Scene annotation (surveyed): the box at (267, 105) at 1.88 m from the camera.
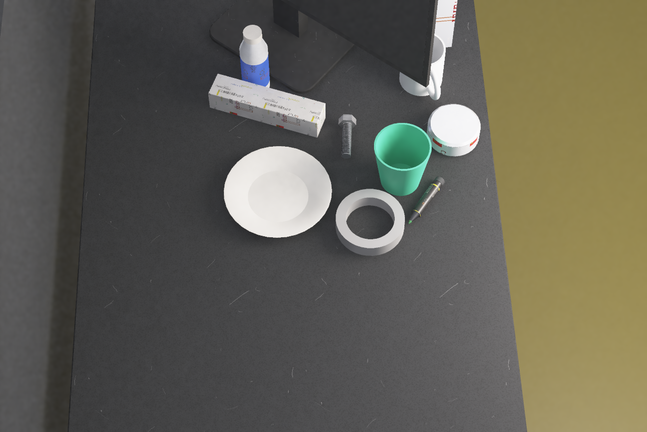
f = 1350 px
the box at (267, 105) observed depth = 1.88 m
